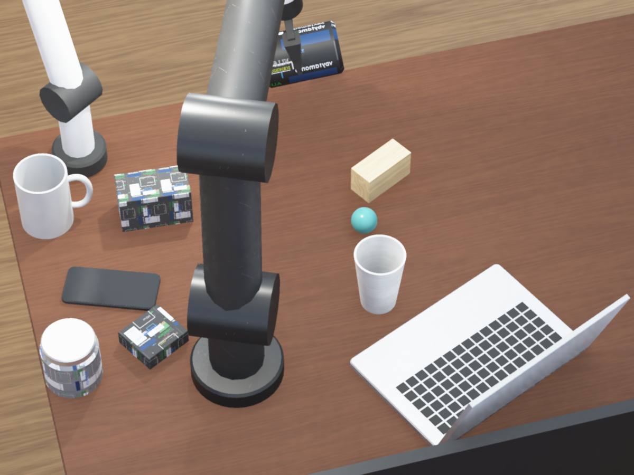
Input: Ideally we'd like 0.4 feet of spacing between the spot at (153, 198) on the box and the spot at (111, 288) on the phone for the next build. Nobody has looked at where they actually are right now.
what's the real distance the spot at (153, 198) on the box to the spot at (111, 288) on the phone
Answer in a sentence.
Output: It comes to 0.5 feet.
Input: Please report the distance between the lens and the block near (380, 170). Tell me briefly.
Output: Roughly 10.4 feet.
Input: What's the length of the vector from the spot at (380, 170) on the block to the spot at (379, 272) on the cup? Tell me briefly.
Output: About 0.7 feet apart.
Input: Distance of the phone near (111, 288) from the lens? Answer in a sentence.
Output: It's roughly 10.1 feet from the lens.
